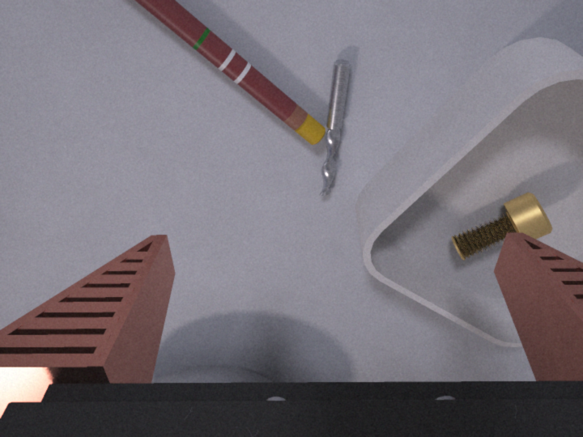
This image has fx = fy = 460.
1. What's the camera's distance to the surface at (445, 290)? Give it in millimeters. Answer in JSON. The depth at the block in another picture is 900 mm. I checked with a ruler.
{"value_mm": 282}
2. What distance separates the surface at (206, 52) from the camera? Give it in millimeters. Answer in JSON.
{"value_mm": 203}
